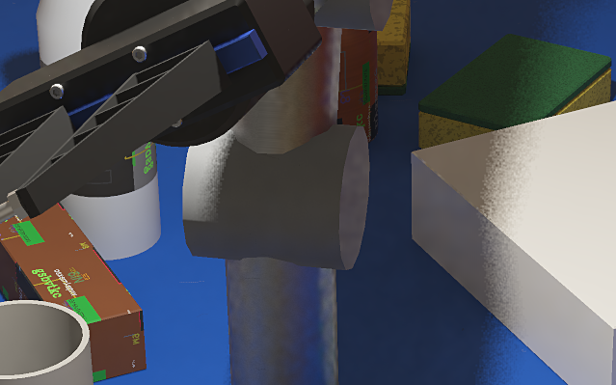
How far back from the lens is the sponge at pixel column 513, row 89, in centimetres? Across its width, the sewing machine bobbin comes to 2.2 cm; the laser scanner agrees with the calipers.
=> 146.6 cm
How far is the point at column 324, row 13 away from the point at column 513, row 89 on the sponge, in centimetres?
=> 54.9 cm
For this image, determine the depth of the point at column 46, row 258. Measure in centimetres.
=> 129.2 cm
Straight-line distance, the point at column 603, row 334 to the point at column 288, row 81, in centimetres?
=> 23.9 cm
